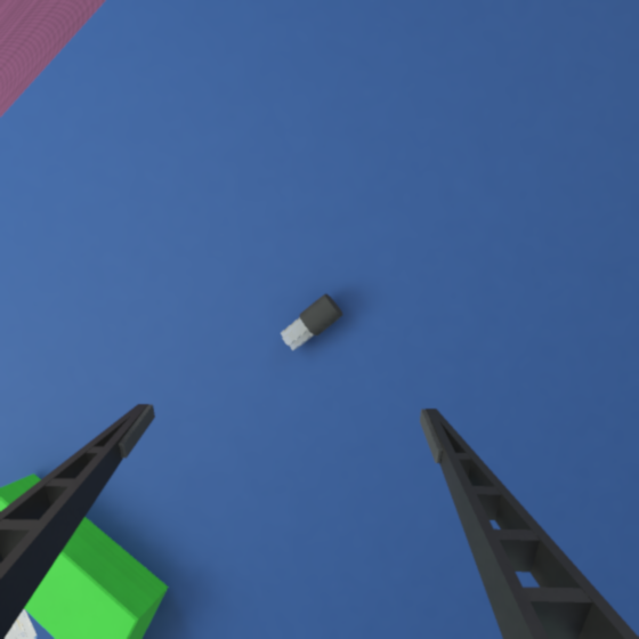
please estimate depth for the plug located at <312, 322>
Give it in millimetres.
201 mm
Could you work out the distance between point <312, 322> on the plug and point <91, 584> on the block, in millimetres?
209 mm
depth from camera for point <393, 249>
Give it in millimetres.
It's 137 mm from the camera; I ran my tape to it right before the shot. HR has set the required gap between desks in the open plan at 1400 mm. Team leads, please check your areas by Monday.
137 mm
